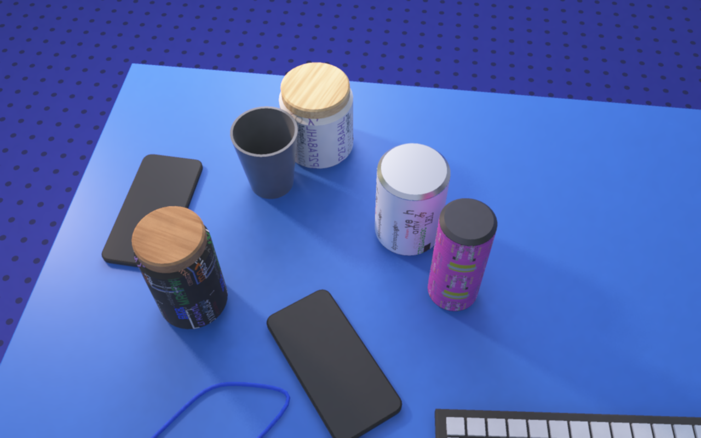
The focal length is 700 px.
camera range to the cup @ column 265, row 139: 80.9cm
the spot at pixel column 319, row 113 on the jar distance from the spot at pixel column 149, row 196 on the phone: 22.4cm
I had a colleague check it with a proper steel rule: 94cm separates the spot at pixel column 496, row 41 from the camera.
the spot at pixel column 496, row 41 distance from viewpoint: 94cm
